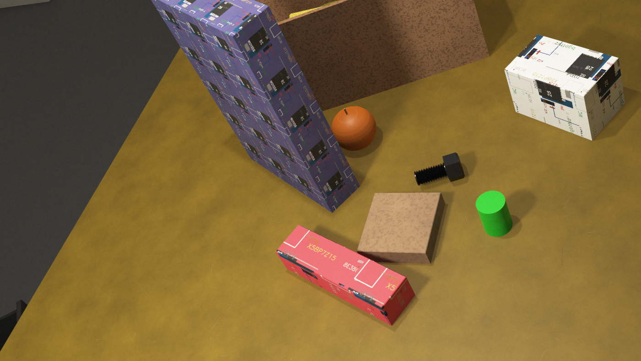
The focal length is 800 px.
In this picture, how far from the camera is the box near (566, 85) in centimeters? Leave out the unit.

96.1

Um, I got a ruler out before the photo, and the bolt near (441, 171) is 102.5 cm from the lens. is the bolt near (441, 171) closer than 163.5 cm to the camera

Yes

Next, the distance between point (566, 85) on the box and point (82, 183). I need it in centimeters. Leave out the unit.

188.1

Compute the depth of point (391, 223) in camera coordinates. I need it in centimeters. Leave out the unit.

99.4

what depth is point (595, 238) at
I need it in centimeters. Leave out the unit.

90.1

